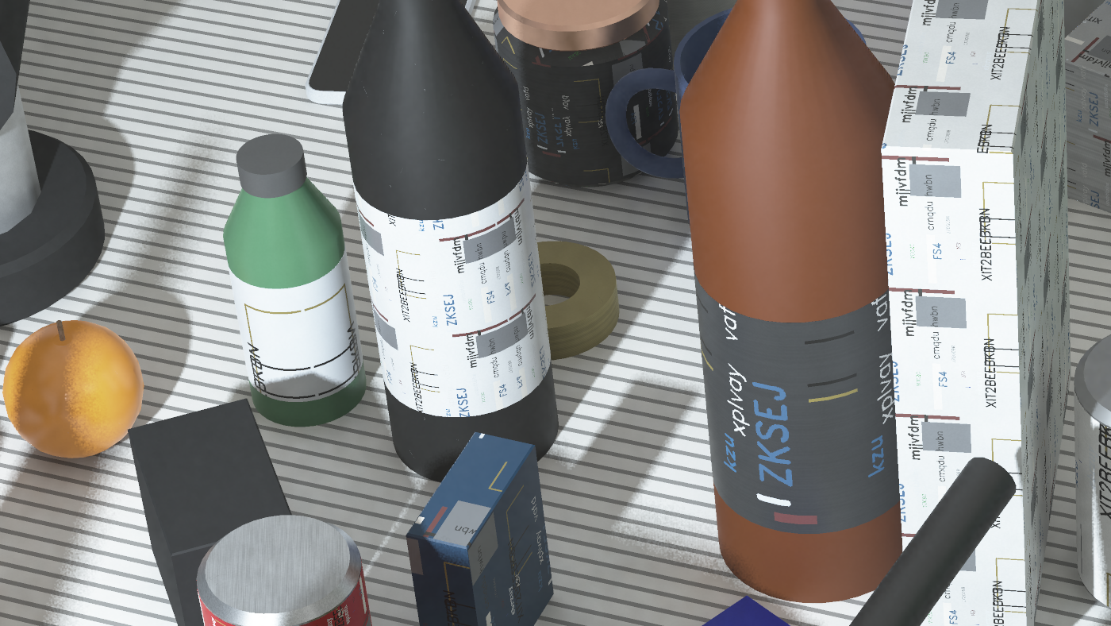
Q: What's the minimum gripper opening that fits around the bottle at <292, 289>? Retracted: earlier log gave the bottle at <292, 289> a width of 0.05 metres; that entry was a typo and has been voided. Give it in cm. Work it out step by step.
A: Distance ≈ 186.7 cm
Endpoints: (232, 289), (348, 270)
Apparent span = √((348 − 232)² + (289 − 270)²) = 118 px
Focal length ≈ 4150 px
Physical span = distance × apparent span / focal length = 186.7 × 118 / 4150 = 5.3 cm
